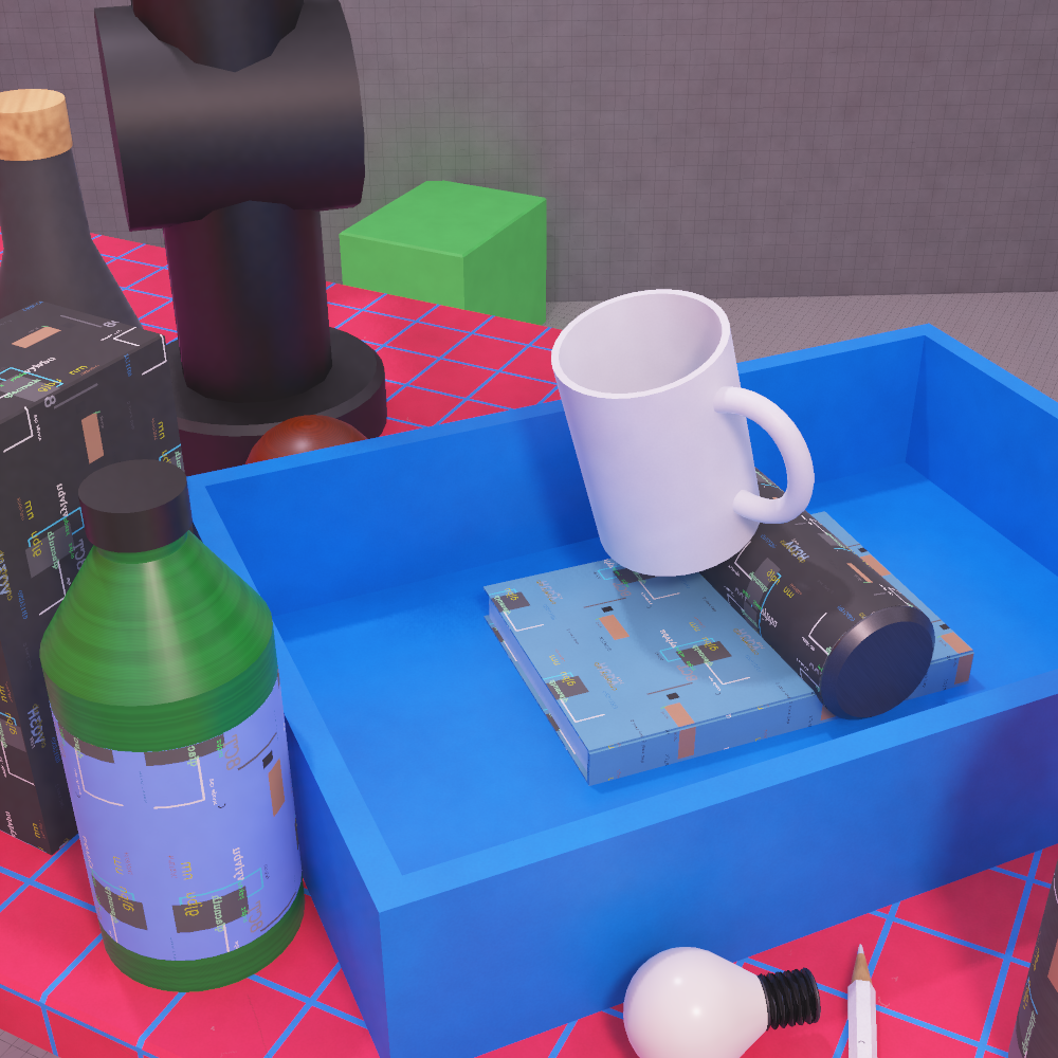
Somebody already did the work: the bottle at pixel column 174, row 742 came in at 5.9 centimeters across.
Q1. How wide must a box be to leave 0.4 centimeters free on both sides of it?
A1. 6.7 centimeters.

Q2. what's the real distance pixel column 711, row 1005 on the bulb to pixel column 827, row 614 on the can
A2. ~16.6 centimeters.

